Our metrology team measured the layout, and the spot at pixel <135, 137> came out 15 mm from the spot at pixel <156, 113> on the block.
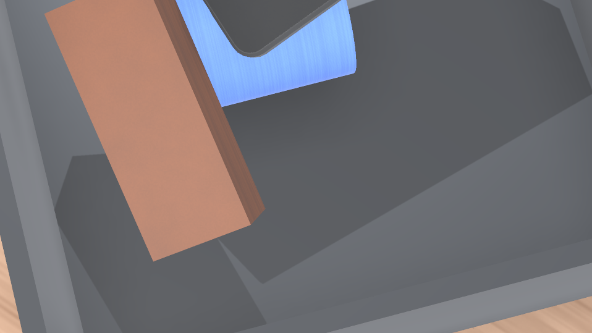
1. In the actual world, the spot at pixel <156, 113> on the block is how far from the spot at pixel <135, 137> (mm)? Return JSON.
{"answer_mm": 15}
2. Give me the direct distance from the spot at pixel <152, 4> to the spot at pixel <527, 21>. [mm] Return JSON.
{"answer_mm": 221}
